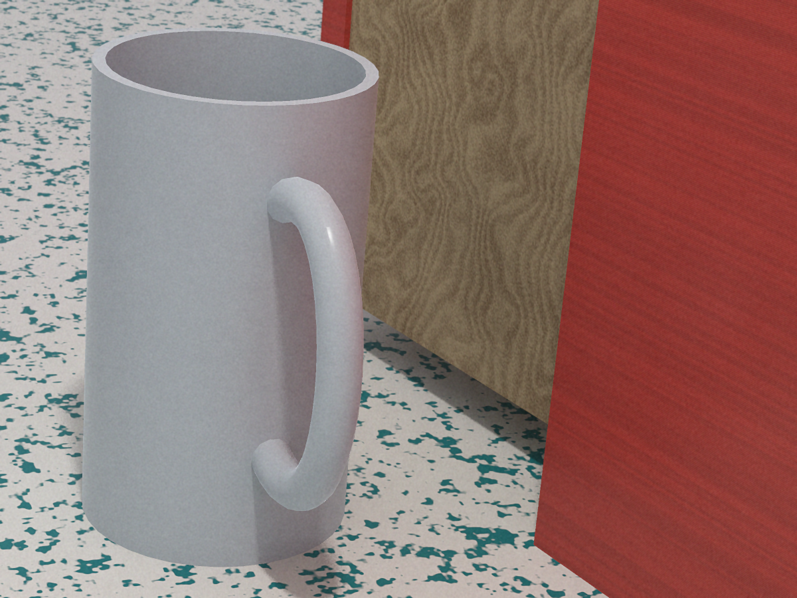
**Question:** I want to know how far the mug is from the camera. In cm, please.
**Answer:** around 43.7 cm

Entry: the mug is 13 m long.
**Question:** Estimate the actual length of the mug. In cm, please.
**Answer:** Roughly 13 cm. The 13 m figure must have the wrong number or unit.

